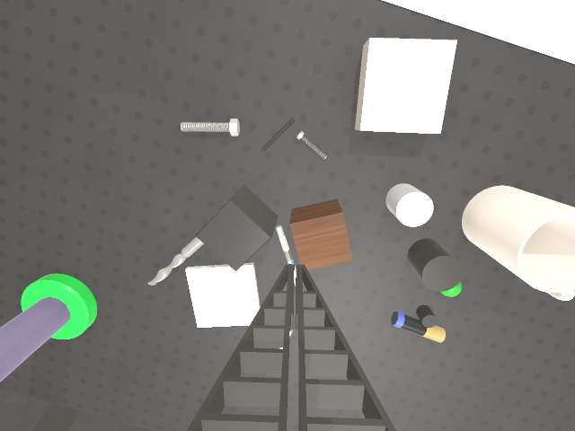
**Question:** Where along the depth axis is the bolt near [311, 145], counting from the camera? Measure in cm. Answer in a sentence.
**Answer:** The distance between the lens and the bolt near [311, 145] is 33.8 centimetres.

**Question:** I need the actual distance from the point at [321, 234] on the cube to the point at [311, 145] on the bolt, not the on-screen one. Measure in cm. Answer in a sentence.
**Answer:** The segment joining the point at [321, 234] on the cube and the point at [311, 145] on the bolt has a length of 9.9 centimetres.

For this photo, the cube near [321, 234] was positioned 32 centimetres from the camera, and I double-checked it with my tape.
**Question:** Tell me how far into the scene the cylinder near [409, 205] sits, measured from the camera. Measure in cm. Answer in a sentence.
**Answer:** The distance between the lens and the cylinder near [409, 205] is 31.7 centimetres.

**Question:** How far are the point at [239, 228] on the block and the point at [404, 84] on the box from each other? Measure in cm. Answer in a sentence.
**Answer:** The distance from the point at [239, 228] on the block to the point at [404, 84] on the box is 20.7 centimetres.

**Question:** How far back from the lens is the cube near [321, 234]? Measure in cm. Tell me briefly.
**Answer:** The cube near [321, 234] is at a depth of 32 centimetres.

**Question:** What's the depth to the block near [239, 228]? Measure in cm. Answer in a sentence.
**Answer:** The distance from the camera to the block near [239, 228] is 30.5 centimetres.

